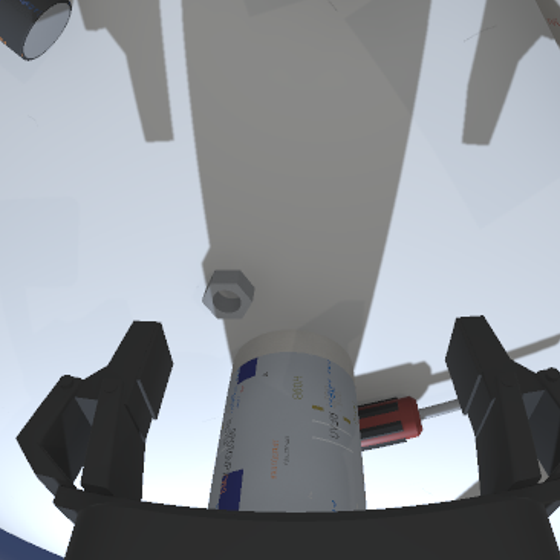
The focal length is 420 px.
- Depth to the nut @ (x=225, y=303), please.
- Maybe 0.188 m.
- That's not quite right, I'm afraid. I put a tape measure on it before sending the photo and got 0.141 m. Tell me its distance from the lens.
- It's 0.141 m, as stated.
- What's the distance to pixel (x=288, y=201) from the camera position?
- Depth: 0.121 m.
